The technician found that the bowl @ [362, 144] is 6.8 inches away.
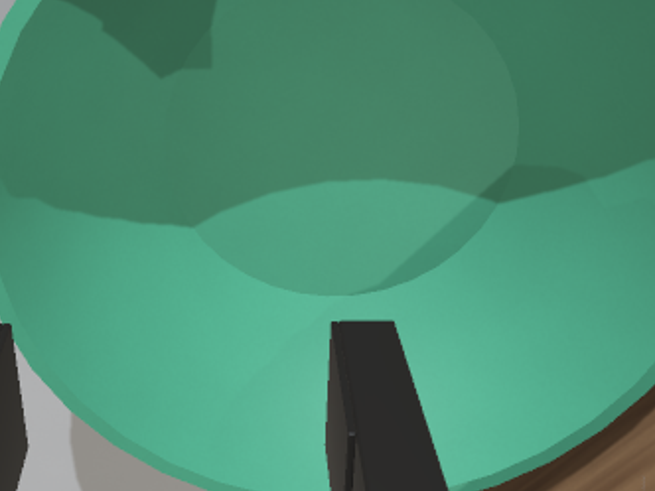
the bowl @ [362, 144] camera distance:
6.8 inches
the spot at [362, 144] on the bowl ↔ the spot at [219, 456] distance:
2.4 inches
